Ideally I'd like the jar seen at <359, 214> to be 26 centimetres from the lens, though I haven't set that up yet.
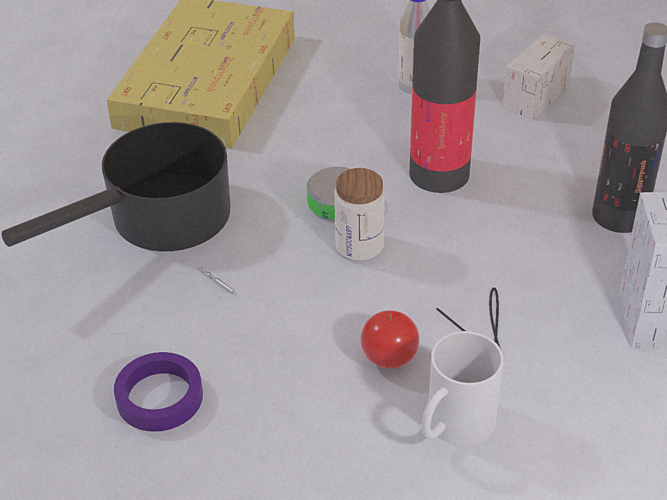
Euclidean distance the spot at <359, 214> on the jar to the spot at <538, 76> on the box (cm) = 42
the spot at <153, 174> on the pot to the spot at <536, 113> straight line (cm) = 59
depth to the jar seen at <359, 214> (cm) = 149
